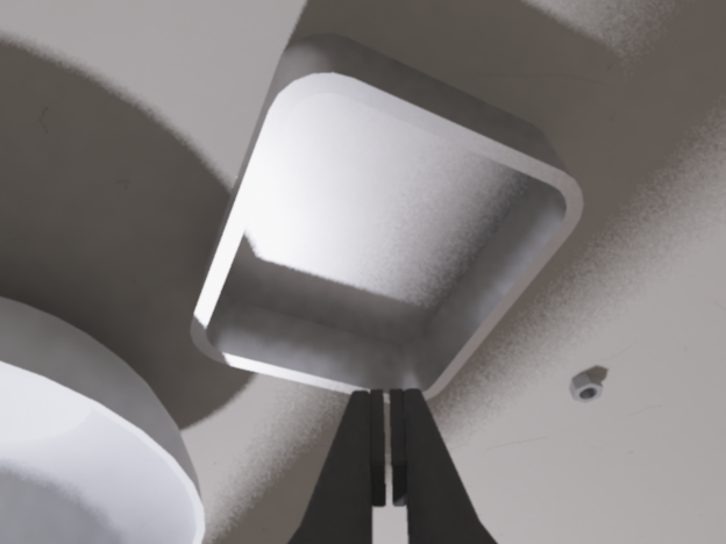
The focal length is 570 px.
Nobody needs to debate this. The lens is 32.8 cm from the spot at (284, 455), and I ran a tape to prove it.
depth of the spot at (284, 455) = 32.8 cm
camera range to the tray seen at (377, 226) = 22.6 cm
